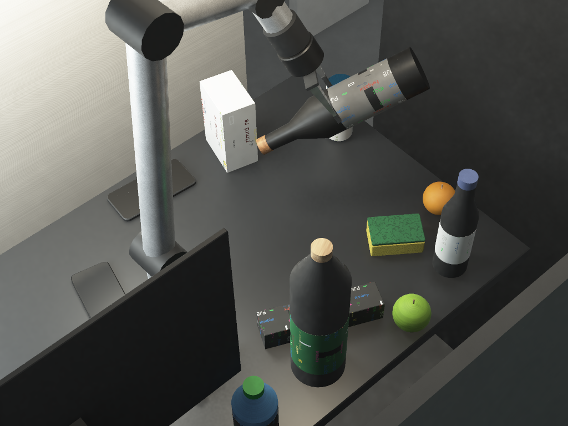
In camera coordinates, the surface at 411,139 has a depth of 221.4 centimetres.
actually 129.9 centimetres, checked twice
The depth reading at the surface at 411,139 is 129.9 centimetres.
